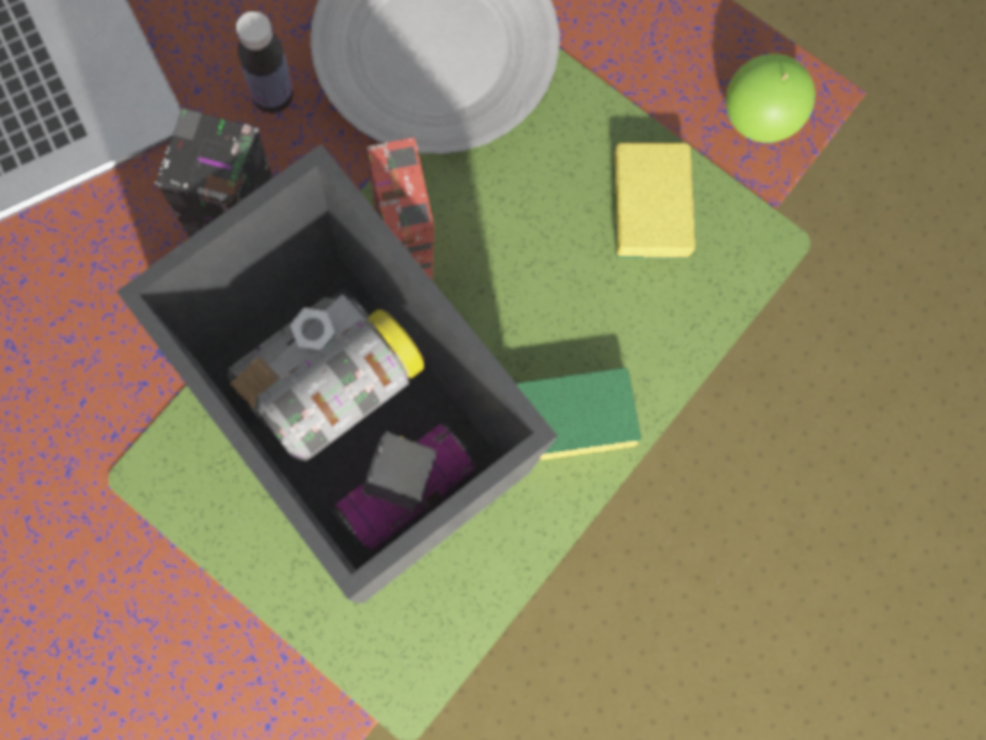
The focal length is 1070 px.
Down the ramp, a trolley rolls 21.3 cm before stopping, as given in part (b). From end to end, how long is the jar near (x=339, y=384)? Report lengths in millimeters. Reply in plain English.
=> It's about 129 mm long.
